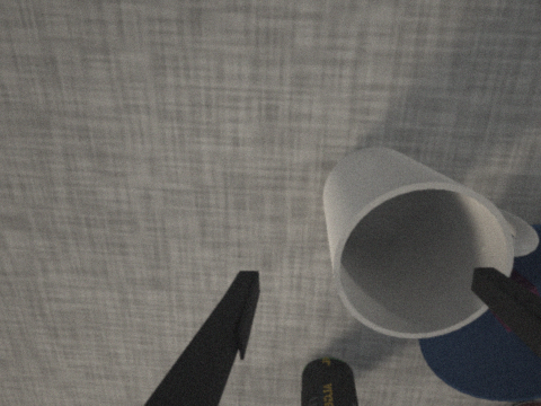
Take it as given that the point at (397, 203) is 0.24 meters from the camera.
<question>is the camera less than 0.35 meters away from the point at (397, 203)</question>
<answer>yes</answer>
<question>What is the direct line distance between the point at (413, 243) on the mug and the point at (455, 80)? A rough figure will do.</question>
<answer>0.13 meters</answer>
